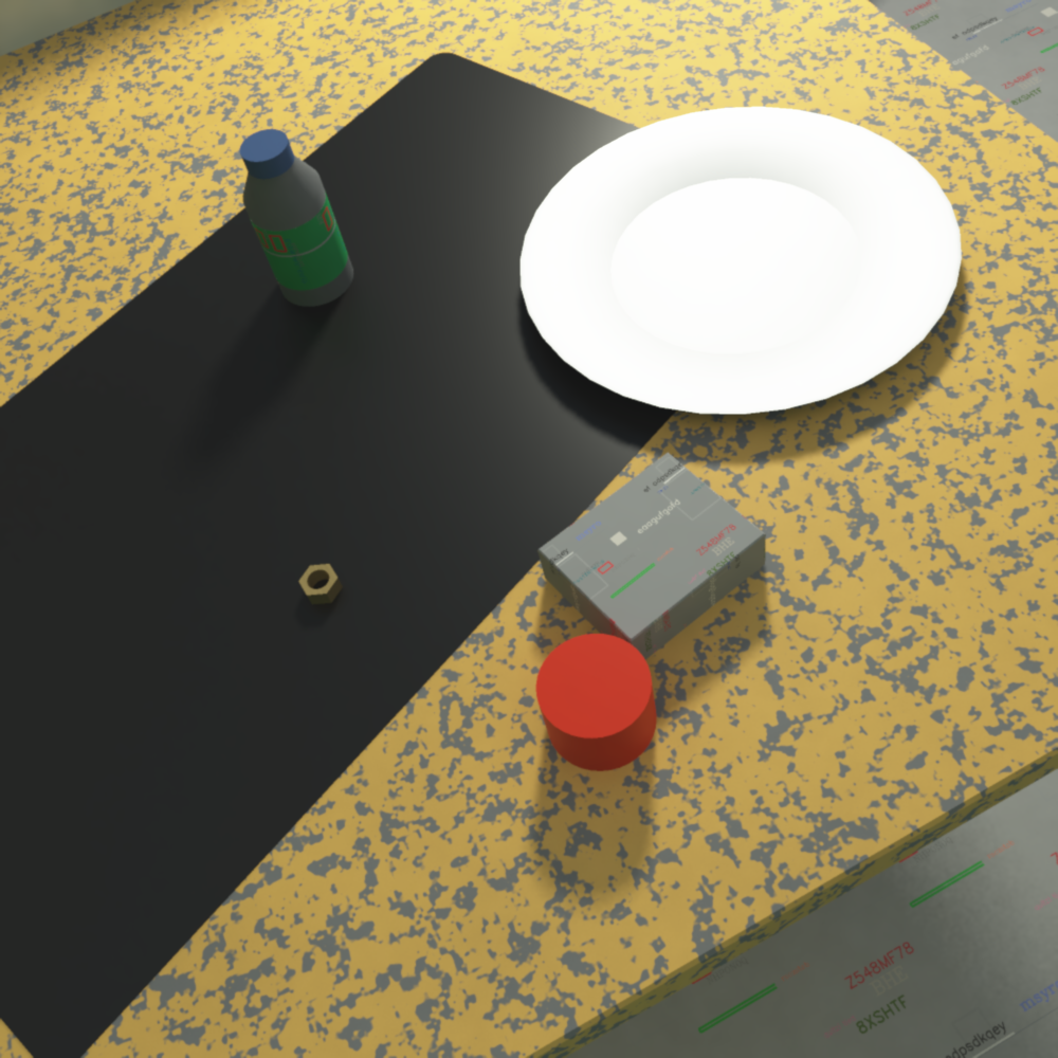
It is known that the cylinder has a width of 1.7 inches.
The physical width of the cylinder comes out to 1.7 inches.
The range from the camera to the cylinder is 18.2 inches.
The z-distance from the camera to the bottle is 23.9 inches.
